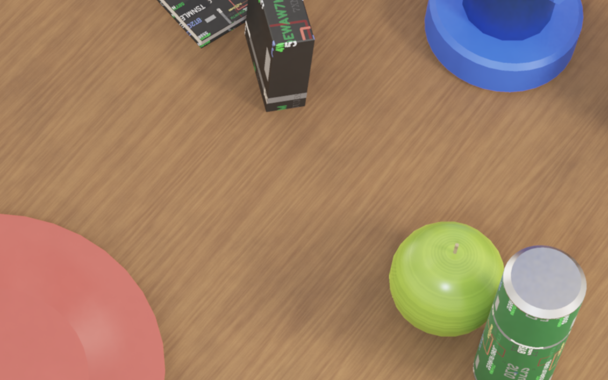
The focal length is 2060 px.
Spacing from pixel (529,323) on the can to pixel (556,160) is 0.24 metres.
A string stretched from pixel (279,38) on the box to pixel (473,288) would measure 0.23 metres.
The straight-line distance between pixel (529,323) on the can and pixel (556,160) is 0.24 metres.
